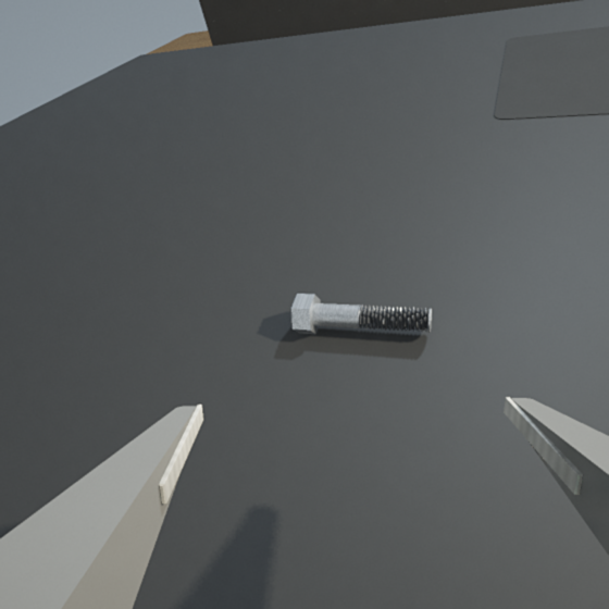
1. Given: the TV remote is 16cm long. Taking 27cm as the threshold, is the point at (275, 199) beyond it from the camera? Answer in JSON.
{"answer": true}
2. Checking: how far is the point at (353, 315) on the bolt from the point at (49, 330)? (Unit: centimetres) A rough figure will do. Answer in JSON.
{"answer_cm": 20}
